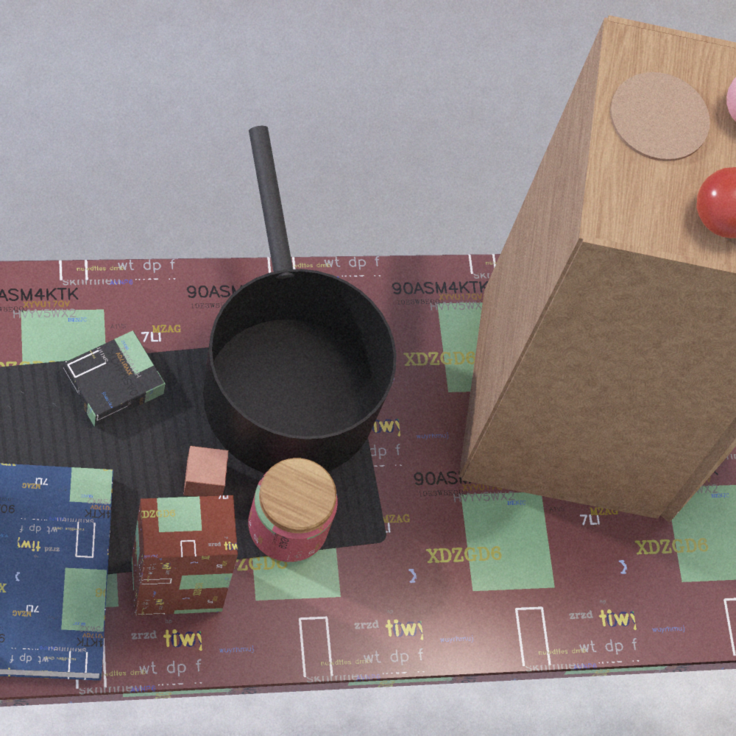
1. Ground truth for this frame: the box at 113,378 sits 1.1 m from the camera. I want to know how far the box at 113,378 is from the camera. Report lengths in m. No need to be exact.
1.1 m.
